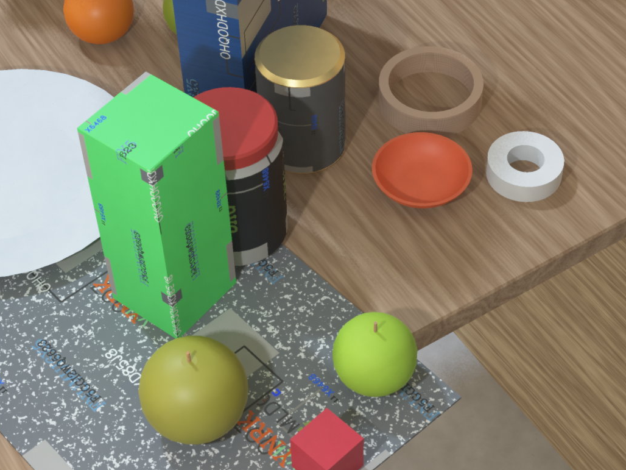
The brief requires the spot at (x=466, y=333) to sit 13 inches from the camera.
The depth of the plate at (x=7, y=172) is 48 inches.
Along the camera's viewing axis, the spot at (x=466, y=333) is 83 inches out.
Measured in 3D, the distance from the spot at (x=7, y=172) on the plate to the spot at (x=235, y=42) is 9 inches.
